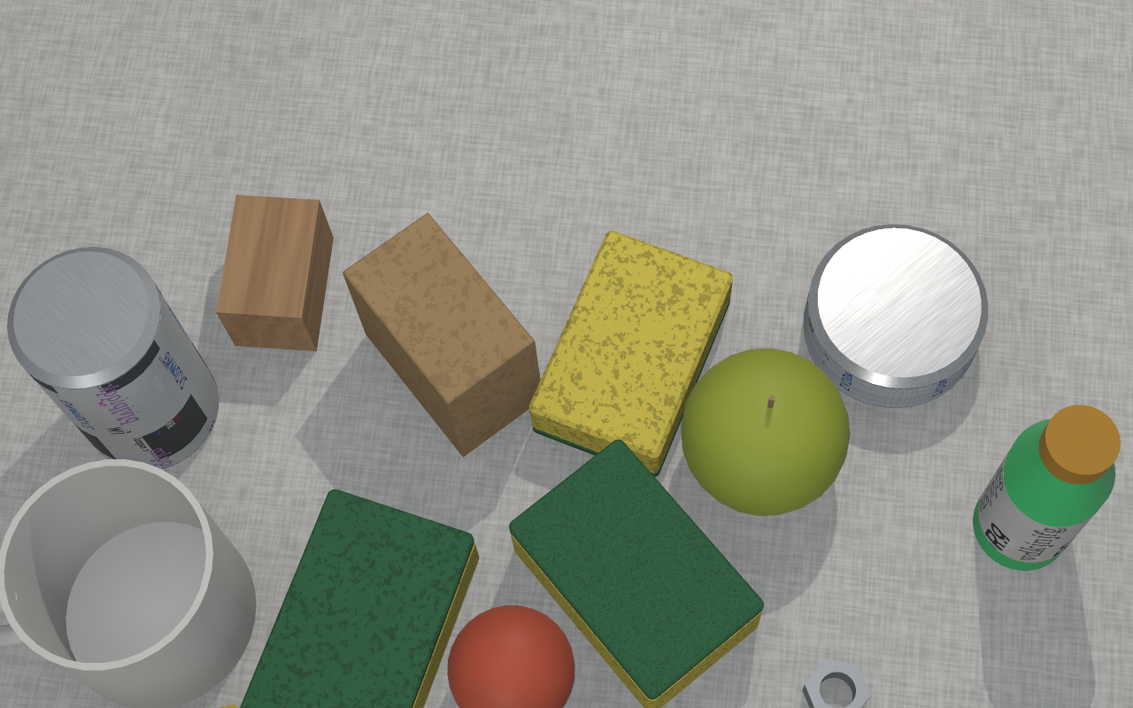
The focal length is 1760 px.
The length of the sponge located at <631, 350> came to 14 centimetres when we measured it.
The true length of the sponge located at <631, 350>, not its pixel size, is 14 centimetres.
